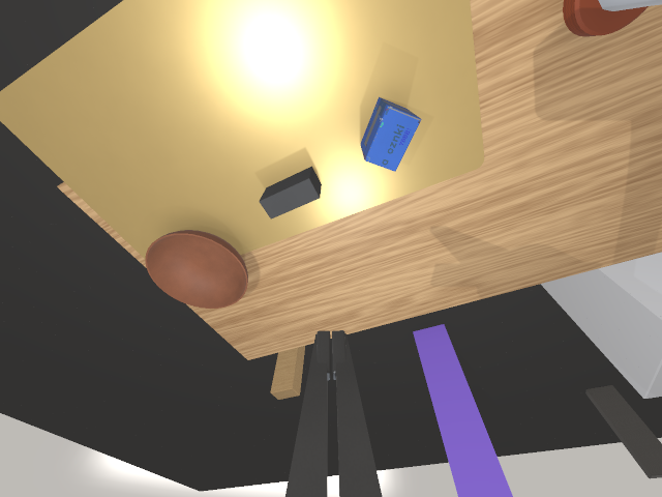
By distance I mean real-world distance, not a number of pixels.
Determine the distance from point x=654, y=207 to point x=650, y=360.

about 95.8 cm

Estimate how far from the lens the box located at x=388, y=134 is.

about 31.4 cm

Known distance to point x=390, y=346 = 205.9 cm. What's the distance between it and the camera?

205.9 cm

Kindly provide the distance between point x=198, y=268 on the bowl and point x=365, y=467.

about 53.6 cm

